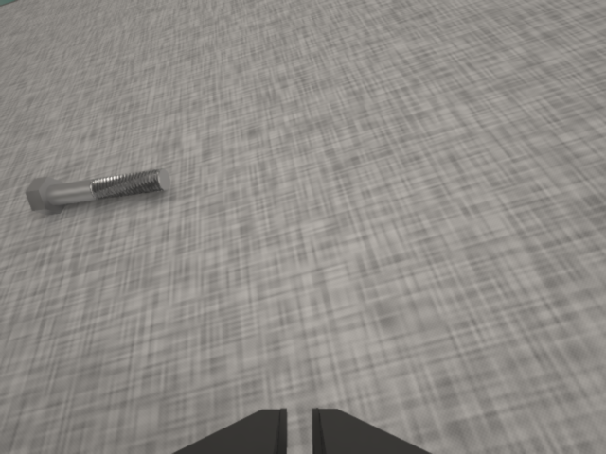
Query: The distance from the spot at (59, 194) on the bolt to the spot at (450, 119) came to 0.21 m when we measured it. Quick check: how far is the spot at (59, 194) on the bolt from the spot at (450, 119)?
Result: That's given as 0.21 m.
